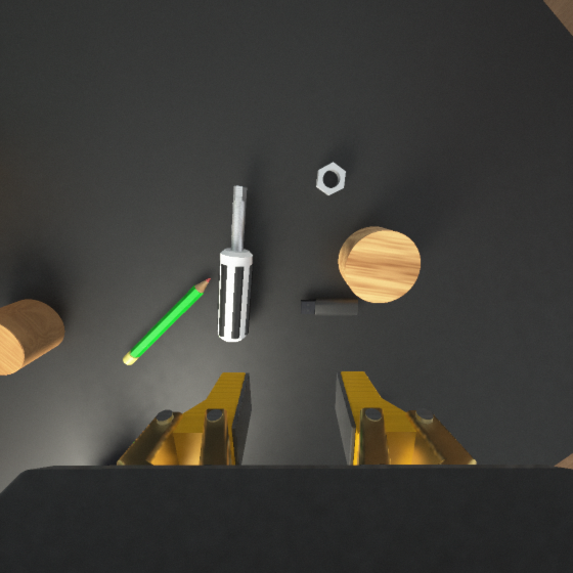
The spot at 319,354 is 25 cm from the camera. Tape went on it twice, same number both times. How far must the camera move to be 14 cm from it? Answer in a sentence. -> Going by the figure you gave, it's 11 cm.
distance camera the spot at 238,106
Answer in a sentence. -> Seen from the camera, the spot at 238,106 lies at a depth of 18.9 cm.
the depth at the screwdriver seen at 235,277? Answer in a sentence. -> The screwdriver seen at 235,277 sits 20.1 cm from the camera.
